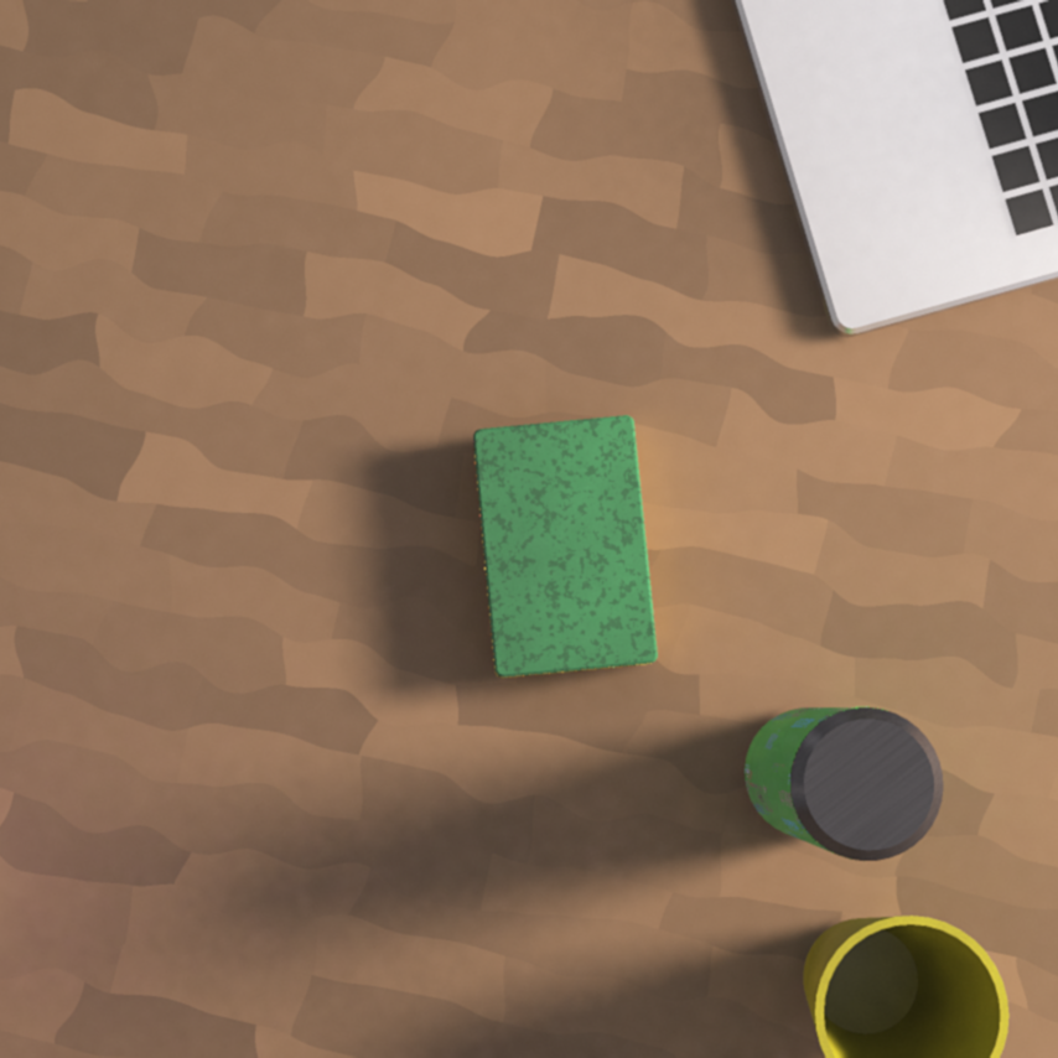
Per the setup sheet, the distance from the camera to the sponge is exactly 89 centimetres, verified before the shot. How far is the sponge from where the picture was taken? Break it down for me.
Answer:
Depth ~ 89.0 cm (your figure)
So the depth is 89.0 cm.
